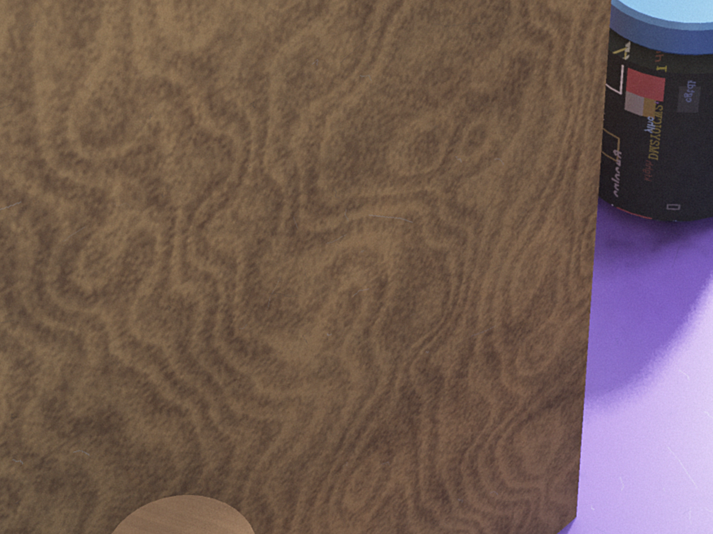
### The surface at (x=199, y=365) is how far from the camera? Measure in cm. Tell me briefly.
Maybe 43.3 cm.

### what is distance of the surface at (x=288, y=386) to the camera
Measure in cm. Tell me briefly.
The surface at (x=288, y=386) sits about 46.5 cm away.

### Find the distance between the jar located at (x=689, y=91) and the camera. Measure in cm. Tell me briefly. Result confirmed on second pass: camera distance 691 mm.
I'll go with the given 69.1 cm.

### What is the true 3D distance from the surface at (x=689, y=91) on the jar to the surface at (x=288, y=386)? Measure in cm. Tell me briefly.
It comes to 28.6 cm.

